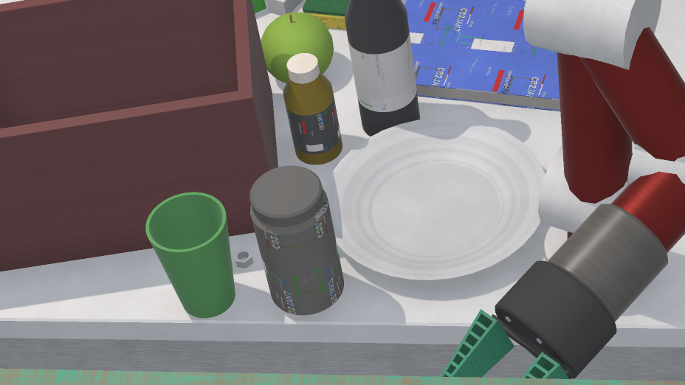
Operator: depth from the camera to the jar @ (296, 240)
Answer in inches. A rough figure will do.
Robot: 49 inches.
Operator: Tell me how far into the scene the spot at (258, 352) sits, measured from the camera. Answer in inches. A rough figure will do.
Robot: 86 inches.
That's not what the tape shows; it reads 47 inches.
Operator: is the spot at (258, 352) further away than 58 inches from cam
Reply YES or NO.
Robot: NO.
